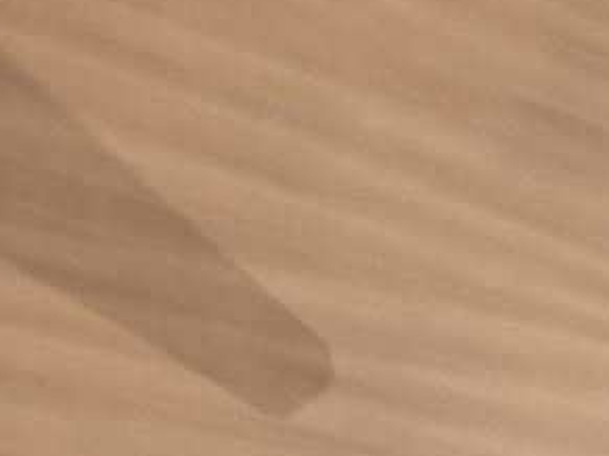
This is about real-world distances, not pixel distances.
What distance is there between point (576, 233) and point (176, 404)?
7.8 cm
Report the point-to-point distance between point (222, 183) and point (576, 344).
7.2 cm
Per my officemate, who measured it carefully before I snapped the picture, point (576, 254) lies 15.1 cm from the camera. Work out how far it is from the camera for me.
15.1 cm
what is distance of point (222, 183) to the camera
14.1 cm
